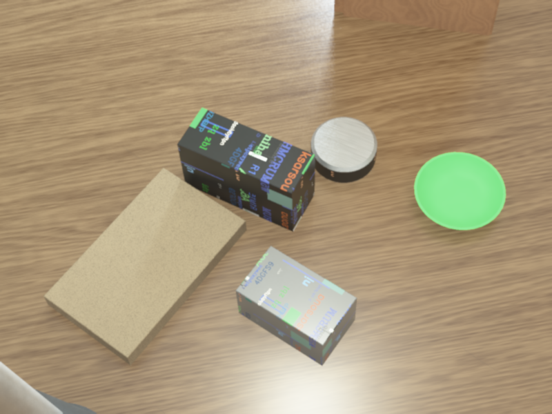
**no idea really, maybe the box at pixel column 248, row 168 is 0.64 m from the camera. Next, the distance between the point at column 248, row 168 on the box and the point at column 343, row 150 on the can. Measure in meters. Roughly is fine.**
They're about 0.15 m apart.

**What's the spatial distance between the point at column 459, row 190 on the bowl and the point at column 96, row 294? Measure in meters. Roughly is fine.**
That's roughly 0.47 m.

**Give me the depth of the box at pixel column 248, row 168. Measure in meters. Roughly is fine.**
It's roughly 1.21 m from the lens.

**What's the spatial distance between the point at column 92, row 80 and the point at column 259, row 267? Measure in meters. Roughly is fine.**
About 0.41 m apart.

